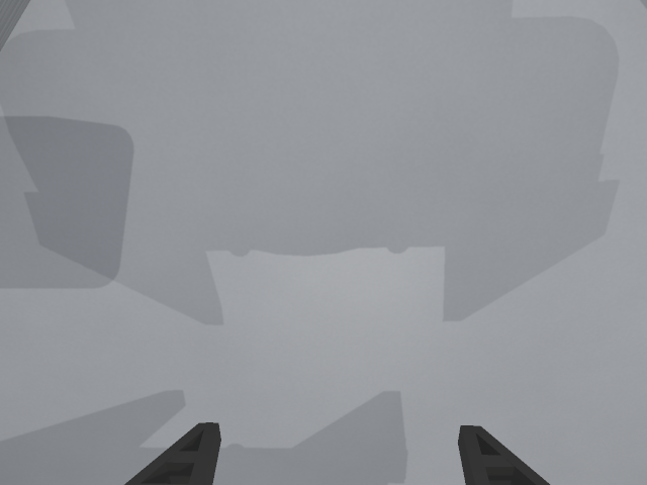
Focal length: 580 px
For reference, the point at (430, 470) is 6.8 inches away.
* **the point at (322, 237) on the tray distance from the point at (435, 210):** 1 inch
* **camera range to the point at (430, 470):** 6.8 inches
